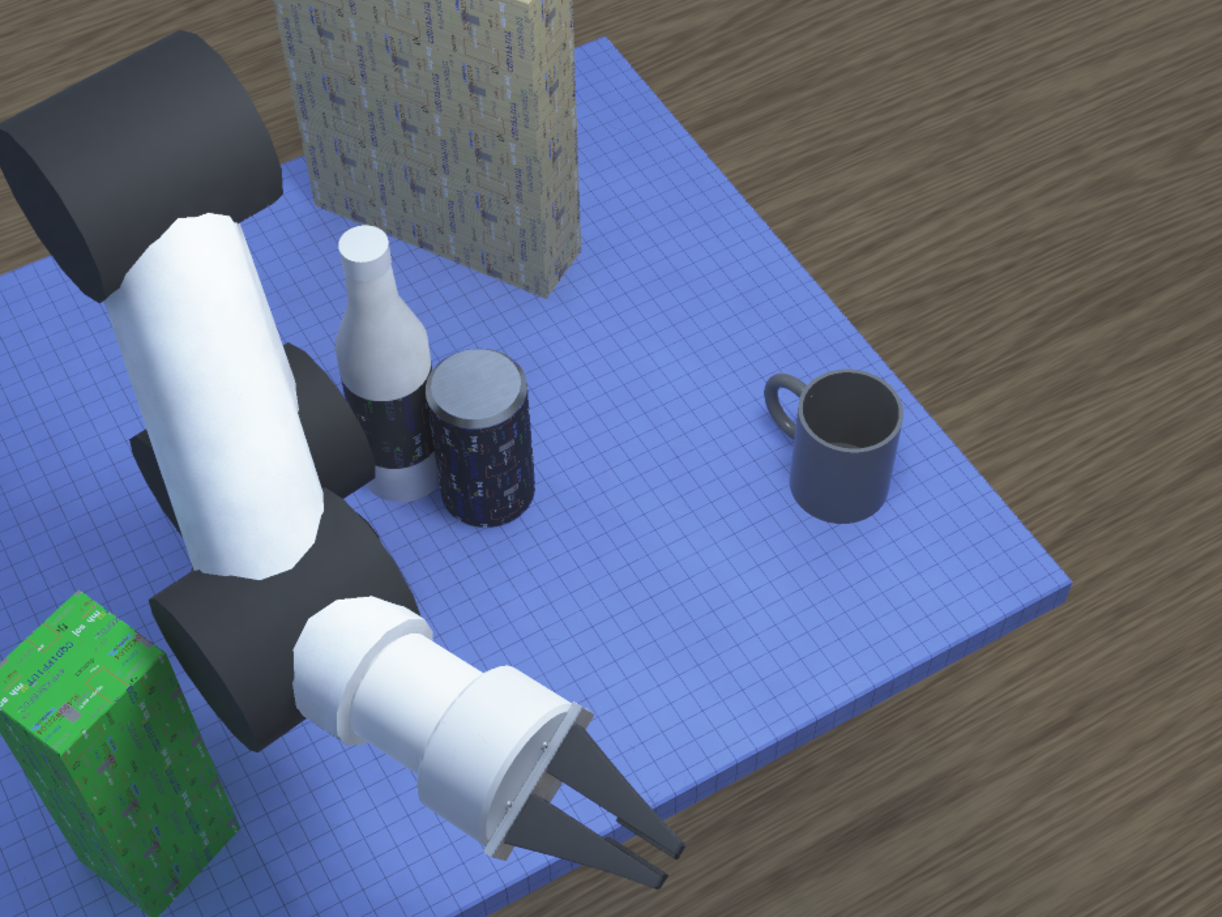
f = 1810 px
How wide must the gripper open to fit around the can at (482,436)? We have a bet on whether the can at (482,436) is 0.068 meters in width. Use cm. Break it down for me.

Distance ≈ 117.9 cm
Endpoints: (433, 442), (531, 434)
Size in pixels = √((531 − 433)² + (442 − 434)²) = 98 px
Actual size = distance × size in pixels ÷ focal length = 117.9 × 98 ÷ 1810 = 6.4 cm
